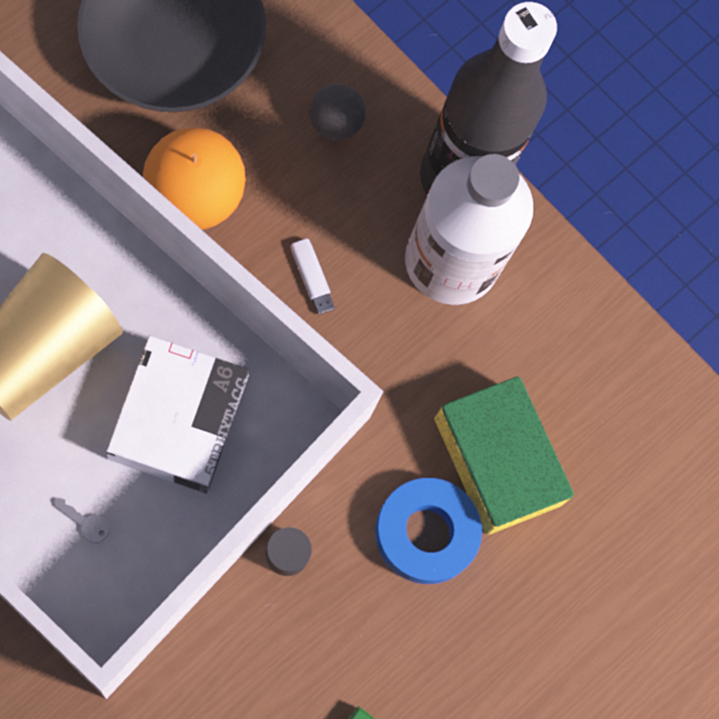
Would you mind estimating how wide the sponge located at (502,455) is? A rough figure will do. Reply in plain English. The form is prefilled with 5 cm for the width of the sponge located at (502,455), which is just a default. The width across the sponge located at (502,455) works out to 6 cm.
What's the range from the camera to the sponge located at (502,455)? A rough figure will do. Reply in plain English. Measured from the camera, the sponge located at (502,455) is 108 cm away.
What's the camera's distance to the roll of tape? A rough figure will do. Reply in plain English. The camera depth at the roll of tape is 108 cm.
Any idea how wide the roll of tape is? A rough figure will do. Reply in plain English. The width of the roll of tape is 7 cm.
